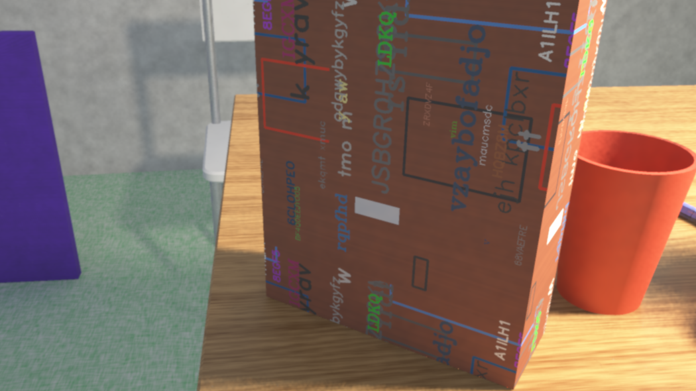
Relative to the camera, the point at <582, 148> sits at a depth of 39.8 cm.
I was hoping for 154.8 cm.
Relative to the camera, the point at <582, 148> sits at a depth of 39.8 cm.
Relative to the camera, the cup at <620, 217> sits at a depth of 35.2 cm.
